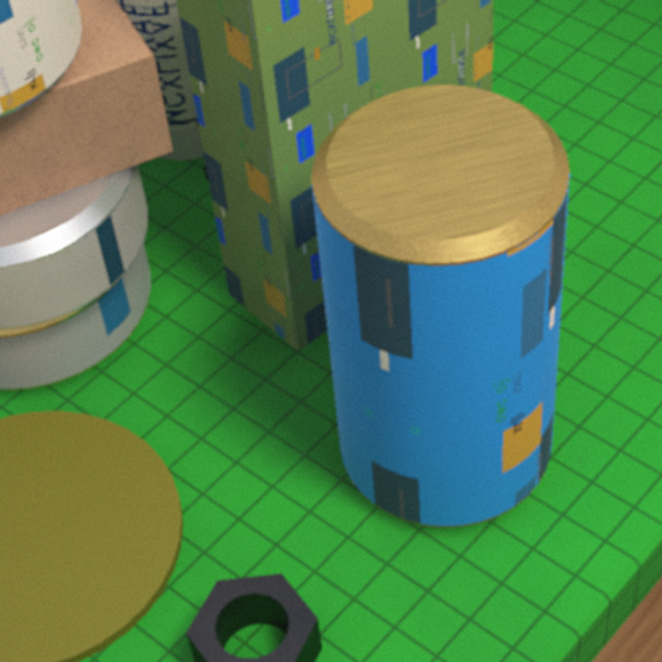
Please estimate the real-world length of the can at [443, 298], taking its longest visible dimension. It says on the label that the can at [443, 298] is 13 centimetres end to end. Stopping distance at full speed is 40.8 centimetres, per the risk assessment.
13 centimetres.
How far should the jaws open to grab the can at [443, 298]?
6.2 centimetres.
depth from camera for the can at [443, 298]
37.9 centimetres.
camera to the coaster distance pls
46.1 centimetres.
